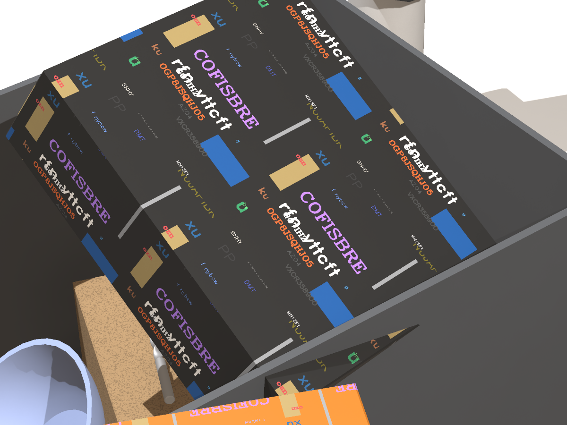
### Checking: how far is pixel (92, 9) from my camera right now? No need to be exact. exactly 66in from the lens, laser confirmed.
You said it's 66in.

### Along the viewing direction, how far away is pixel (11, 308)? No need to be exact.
It's 48in away.

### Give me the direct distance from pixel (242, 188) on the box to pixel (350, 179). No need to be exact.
3in

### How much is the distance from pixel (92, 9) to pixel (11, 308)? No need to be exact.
Straight line: 21in.

